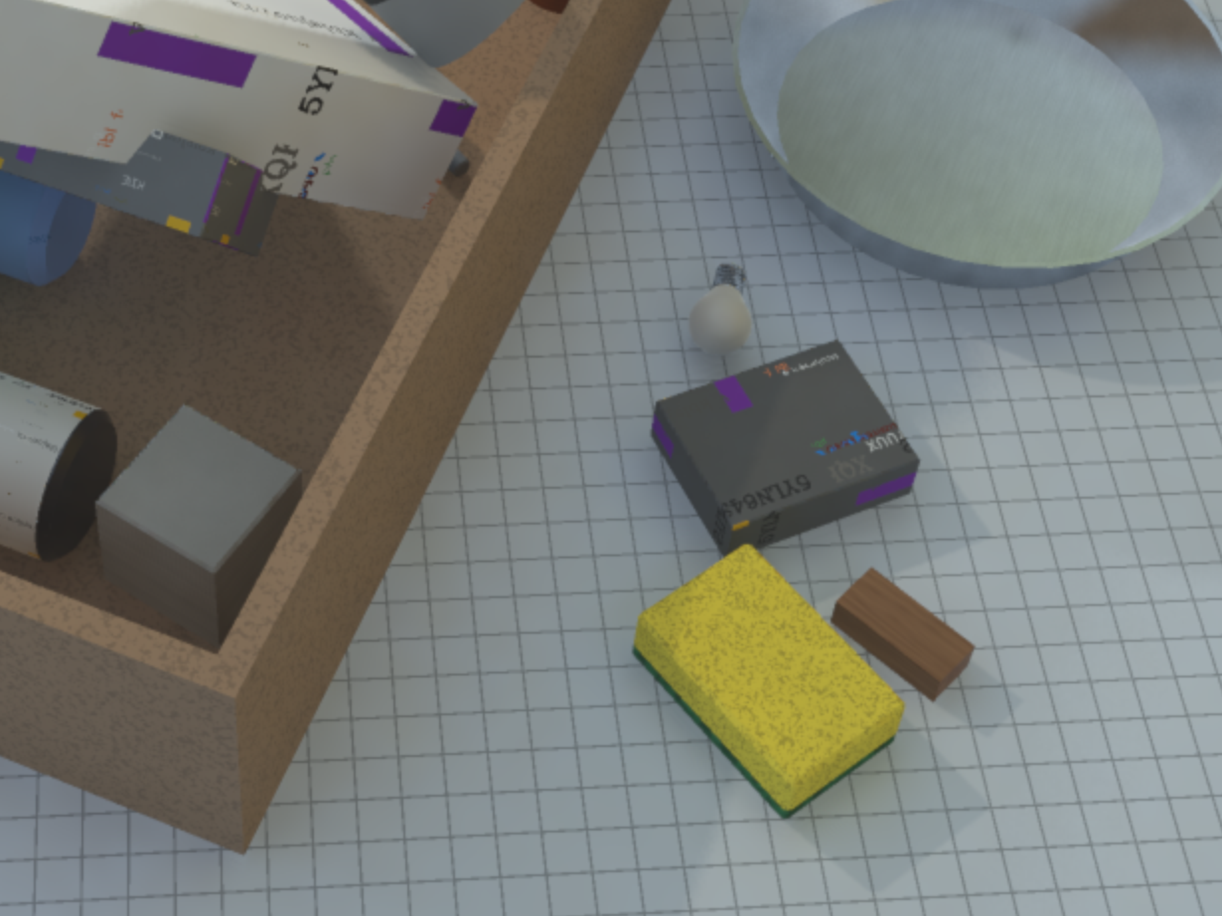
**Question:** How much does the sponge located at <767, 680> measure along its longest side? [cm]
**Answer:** around 9.7 cm

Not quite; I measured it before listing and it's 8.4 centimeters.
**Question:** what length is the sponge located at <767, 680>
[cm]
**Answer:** 8.4 cm

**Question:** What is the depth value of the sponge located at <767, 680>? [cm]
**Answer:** around 84.4 cm

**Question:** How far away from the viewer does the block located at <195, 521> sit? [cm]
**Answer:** around 84.8 cm

